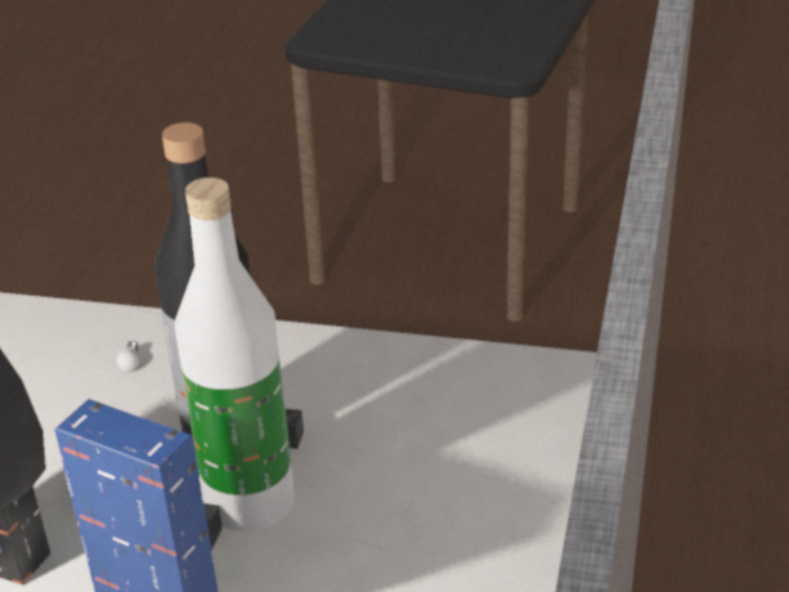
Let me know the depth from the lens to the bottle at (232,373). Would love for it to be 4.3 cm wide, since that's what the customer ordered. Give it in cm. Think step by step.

Actual span ≈ 7.4 cm
Opposite edges: (180, 362), (277, 346)
Apparent span = √((277 - 180)² + (362 - 346)²) = 98 px
Focal length ≈ 1450 px
Depth = focal length · actual span / apparent span = 1450 · 7.4 / 98 = 109.5 cm
